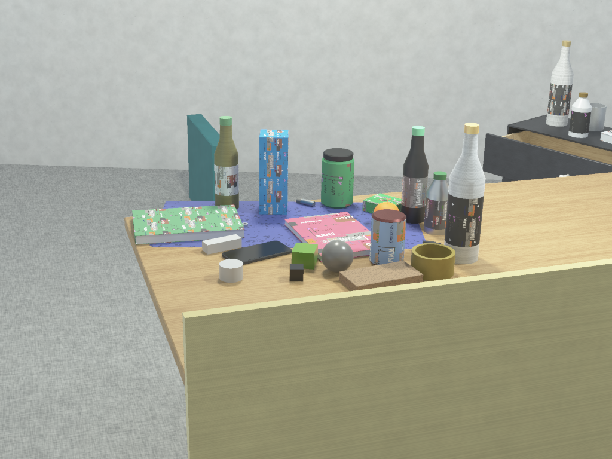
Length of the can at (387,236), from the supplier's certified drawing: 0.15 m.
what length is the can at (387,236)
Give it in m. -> It's 0.15 m.
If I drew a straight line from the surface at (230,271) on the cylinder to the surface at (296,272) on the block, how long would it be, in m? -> I get 0.18 m.
